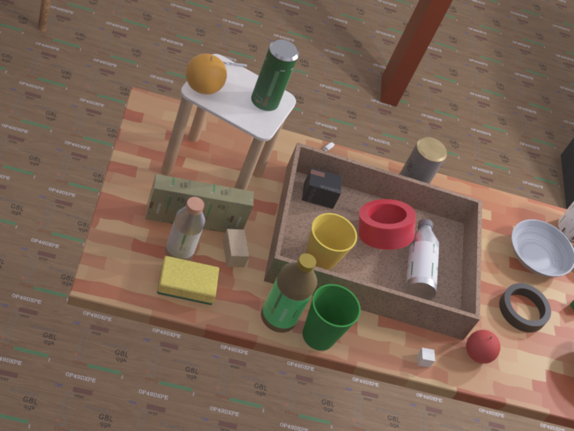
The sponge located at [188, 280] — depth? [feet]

5.8

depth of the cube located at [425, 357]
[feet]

6

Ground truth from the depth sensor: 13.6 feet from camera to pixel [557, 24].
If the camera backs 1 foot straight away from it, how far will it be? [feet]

14.6

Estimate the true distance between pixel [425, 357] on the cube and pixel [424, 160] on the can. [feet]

1.4

